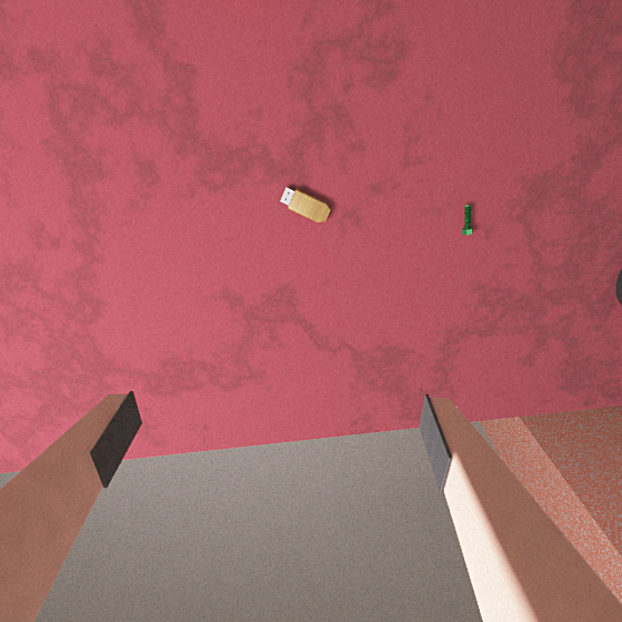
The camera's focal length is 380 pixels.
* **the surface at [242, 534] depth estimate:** 178.6 centimetres.
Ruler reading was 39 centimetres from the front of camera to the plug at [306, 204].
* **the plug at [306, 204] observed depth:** 39 centimetres.
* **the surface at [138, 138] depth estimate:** 37.2 centimetres.
